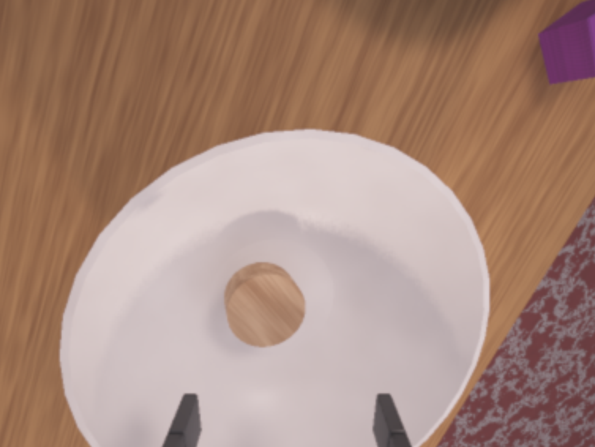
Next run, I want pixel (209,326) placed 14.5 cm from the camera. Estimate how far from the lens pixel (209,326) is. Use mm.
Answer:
211
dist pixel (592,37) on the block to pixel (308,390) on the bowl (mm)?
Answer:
253
